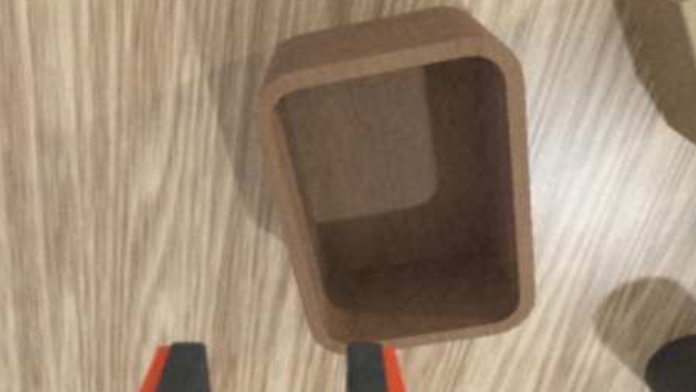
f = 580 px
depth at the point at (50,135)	26.5 centimetres
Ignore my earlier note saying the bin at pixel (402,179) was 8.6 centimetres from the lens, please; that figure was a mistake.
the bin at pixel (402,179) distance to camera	28 centimetres
